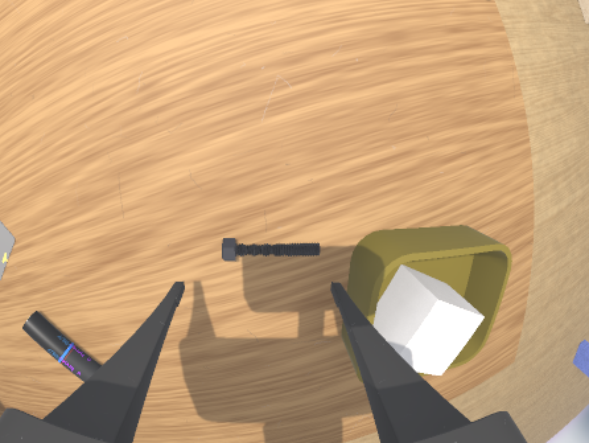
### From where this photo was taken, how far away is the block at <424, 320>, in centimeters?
15

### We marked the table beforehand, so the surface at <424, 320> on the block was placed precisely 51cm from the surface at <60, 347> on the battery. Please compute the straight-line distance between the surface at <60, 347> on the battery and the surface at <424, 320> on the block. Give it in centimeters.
51

